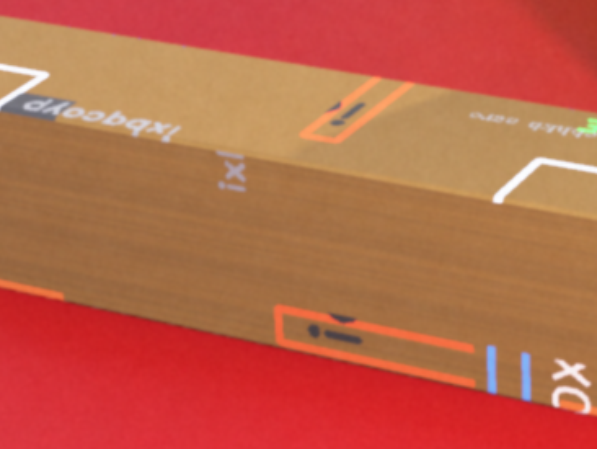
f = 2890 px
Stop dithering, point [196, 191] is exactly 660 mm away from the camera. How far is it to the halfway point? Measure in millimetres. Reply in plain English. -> That comes to 330 mm.
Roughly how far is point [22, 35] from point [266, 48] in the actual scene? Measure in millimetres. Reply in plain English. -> The segment joining point [22, 35] and point [266, 48] has a length of 131 mm.
